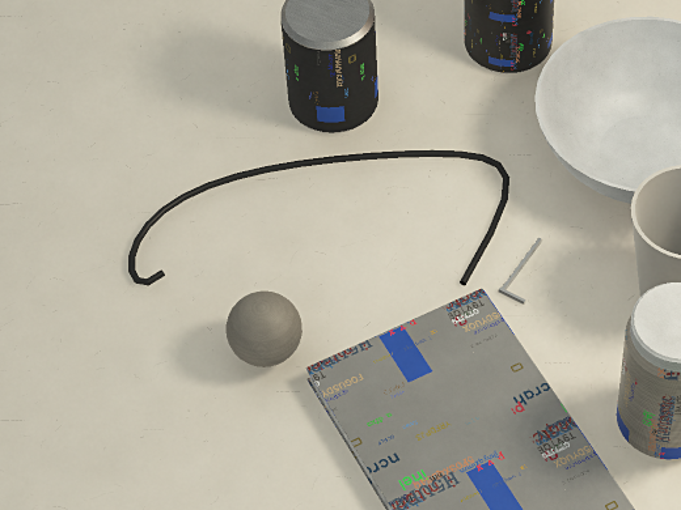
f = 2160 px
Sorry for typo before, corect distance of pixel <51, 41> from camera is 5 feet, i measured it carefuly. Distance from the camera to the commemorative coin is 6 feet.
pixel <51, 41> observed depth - 5 feet
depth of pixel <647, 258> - 4 feet
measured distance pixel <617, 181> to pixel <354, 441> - 1 foot
